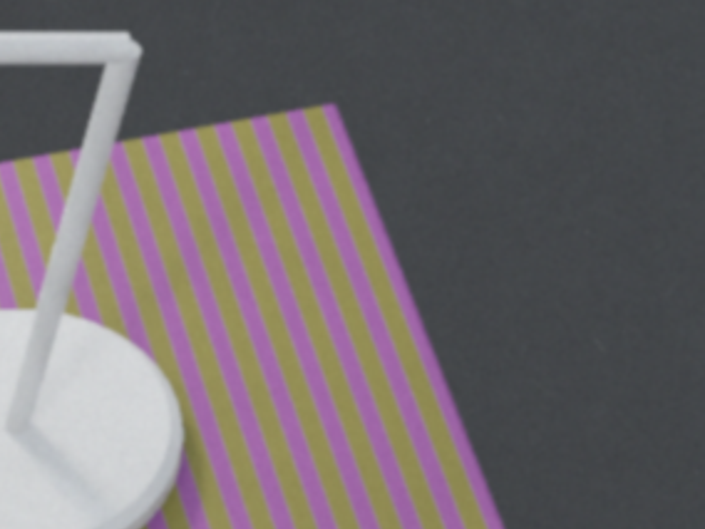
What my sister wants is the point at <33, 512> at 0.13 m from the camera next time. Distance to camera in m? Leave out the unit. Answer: 1.65
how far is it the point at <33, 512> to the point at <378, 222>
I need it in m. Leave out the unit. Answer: 0.25
